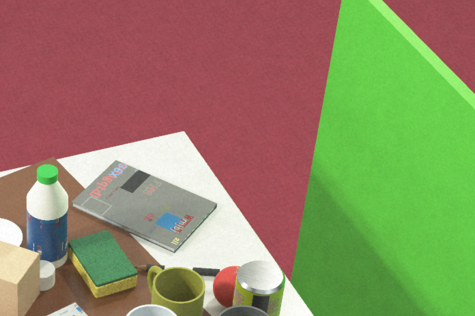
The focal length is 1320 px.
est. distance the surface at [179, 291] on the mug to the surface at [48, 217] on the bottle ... 0.22 m
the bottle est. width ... 0.06 m
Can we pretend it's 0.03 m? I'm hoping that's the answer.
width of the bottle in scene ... 0.06 m
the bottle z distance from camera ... 1.89 m
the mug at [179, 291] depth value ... 1.87 m
